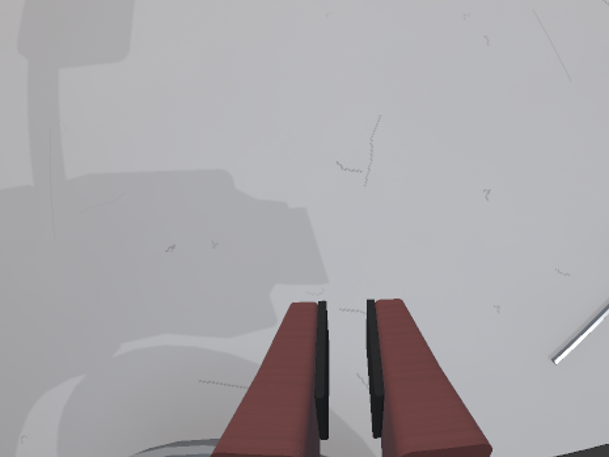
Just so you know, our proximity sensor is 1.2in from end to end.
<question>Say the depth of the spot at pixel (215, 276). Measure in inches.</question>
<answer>It's roughly 7in from the lens.</answer>
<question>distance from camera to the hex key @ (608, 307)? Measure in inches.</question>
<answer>I'd say 6in.</answer>
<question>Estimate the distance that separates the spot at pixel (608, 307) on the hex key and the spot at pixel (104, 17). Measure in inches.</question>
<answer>It comes to 10in.</answer>
